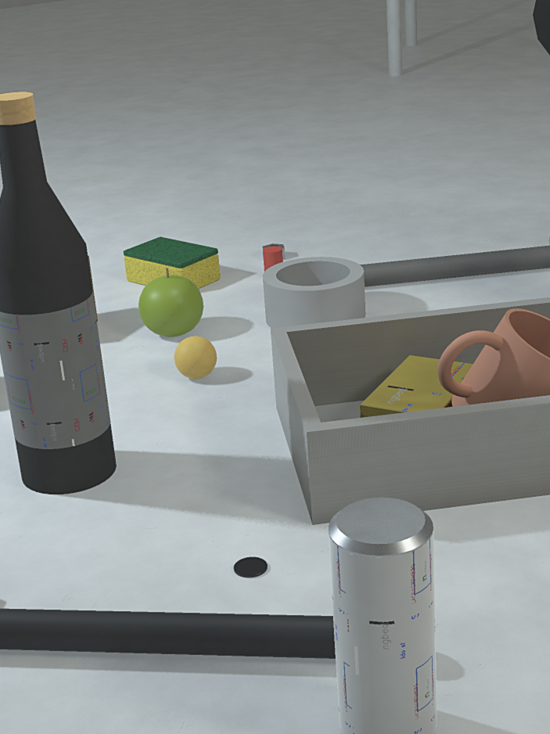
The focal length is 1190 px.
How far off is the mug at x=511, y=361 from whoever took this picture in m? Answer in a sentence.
The distance from the camera to the mug at x=511, y=361 is 0.858 m.

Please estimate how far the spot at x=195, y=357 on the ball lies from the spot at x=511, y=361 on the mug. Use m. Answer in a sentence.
The vector from the spot at x=195, y=357 on the ball to the spot at x=511, y=361 on the mug has a length of 0.331 m.

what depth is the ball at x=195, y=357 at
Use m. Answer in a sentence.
The range from the camera to the ball at x=195, y=357 is 1.082 m.

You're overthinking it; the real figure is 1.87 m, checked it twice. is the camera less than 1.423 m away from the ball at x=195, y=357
no

